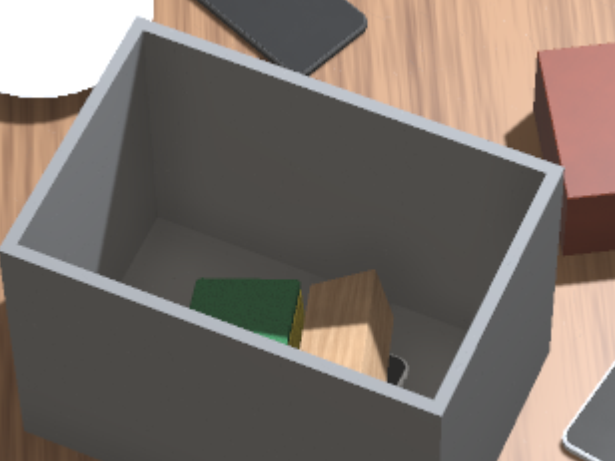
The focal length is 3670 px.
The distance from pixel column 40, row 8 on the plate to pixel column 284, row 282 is 0.32 m.
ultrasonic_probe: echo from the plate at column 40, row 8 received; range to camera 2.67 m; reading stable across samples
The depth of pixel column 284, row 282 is 2.49 m.
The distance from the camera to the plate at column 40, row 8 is 2.67 m.
